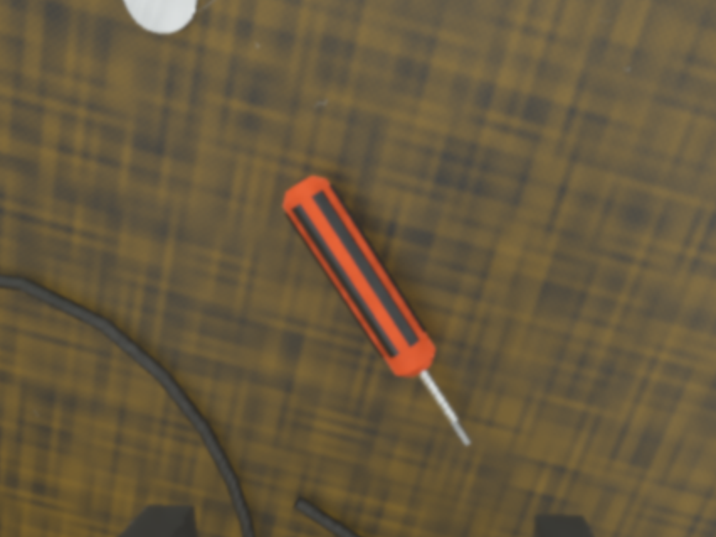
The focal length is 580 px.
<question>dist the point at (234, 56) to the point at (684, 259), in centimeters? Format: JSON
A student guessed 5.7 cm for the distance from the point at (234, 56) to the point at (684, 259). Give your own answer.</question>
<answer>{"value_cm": 15.4}</answer>
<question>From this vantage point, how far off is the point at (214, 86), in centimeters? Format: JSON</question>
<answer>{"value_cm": 18.5}</answer>
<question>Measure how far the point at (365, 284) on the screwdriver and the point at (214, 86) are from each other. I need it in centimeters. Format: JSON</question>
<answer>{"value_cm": 7.6}</answer>
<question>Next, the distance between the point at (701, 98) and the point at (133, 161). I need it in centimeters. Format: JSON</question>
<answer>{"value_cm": 17.6}</answer>
